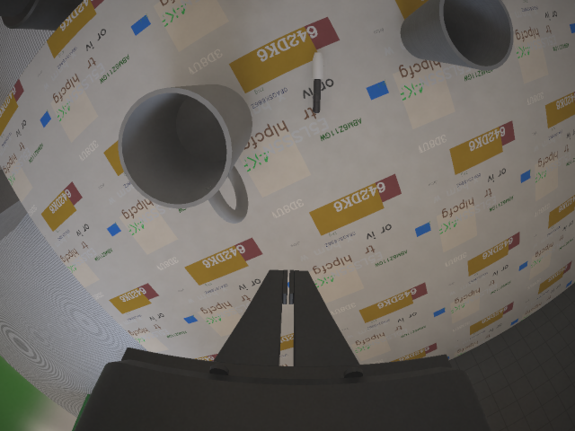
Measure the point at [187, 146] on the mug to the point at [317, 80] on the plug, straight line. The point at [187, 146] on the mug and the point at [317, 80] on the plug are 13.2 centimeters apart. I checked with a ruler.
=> 13.2 centimeters.
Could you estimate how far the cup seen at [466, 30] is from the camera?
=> 16 centimeters.
